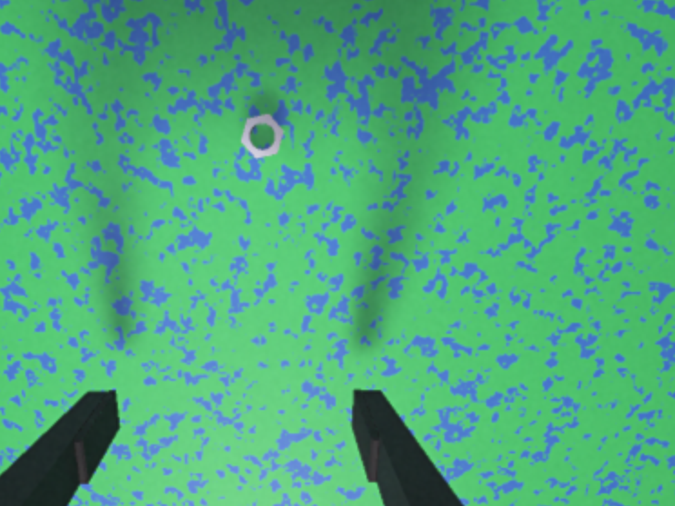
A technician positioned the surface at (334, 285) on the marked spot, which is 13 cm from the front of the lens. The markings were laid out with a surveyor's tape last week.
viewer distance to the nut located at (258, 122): 11.5 cm
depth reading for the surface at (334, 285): 13 cm
